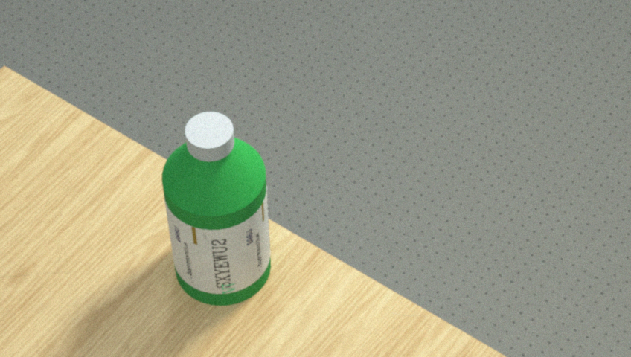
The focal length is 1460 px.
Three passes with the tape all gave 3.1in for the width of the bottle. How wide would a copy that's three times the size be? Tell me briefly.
That would be 9.3in.
